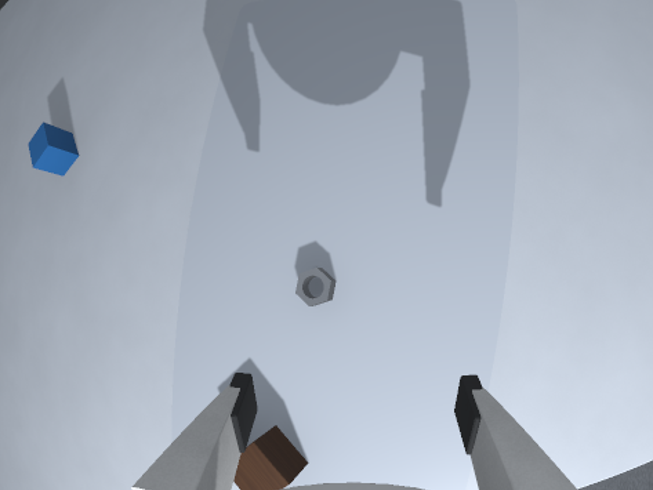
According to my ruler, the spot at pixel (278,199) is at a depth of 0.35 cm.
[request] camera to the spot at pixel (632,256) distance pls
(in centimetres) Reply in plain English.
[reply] Roughly 17.6 cm.
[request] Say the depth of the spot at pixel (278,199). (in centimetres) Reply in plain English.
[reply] Roughly 24.3 cm. The 0.35 cm figure must have the wrong number or unit.
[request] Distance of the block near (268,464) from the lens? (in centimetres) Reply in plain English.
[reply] 19.6 cm from the camera.
